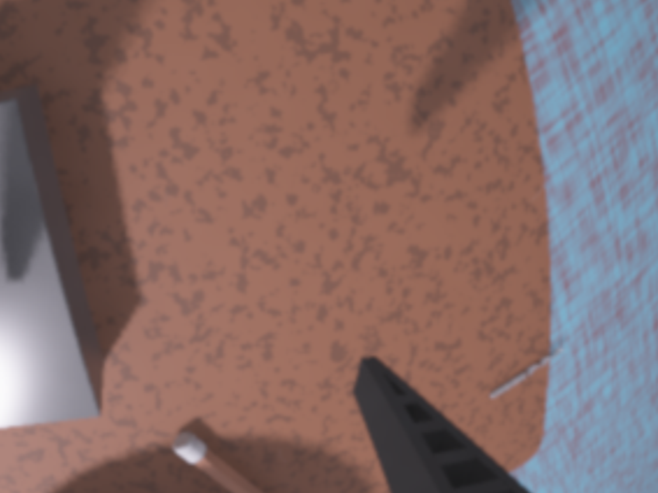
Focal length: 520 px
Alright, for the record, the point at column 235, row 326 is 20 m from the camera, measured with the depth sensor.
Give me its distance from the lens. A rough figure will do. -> I think there's been a mix-up: it looks like 20 cm, not 20 m.
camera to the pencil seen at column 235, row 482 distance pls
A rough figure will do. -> 23 cm
